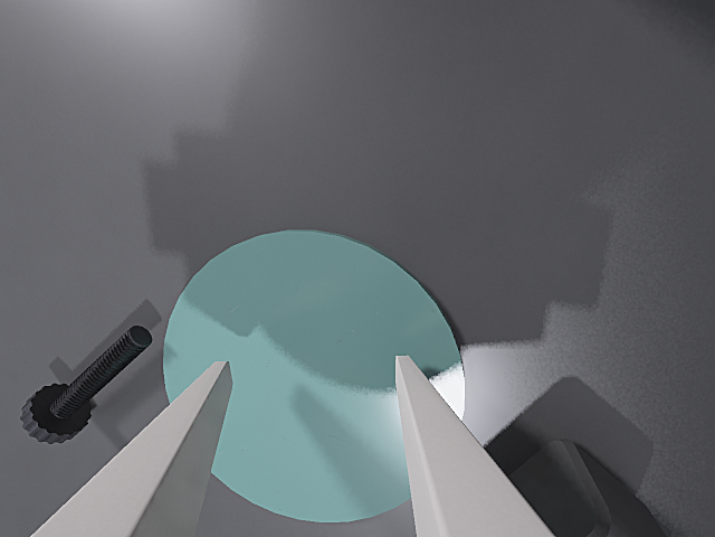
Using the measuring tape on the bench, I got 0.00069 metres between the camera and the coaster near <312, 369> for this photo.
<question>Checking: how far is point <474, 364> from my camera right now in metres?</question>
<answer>Point <474, 364> sits about 0.123 metres away.</answer>
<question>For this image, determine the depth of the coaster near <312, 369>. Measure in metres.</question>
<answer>Roughly 0.128 metres. The 0.00069 metres figure must have the wrong number or unit.</answer>
